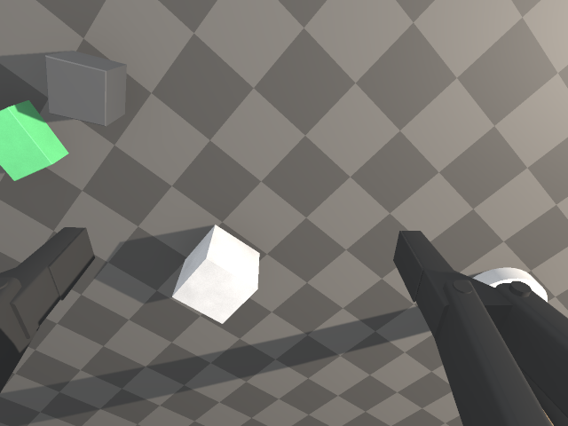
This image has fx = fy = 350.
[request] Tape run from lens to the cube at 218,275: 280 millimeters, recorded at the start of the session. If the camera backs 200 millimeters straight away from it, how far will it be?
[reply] That comes to 480 millimeters.
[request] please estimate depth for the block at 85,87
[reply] That's 221 millimeters.
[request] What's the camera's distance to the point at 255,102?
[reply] 264 millimeters from the camera.
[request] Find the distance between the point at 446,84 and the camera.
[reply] Depth: 262 millimeters.
